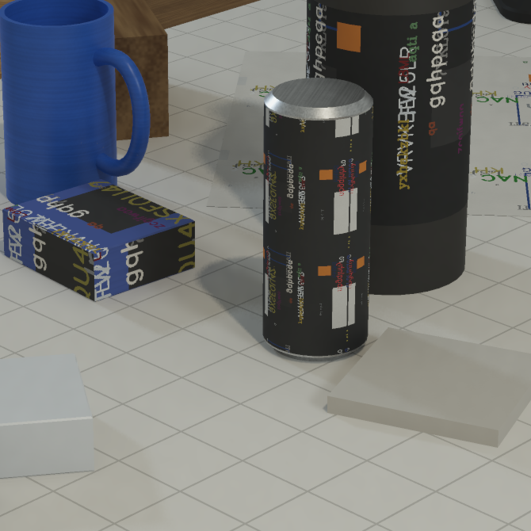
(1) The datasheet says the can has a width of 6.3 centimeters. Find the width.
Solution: 6.3 centimeters
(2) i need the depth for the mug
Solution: 151.2 centimeters
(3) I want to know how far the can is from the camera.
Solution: 127.5 centimeters
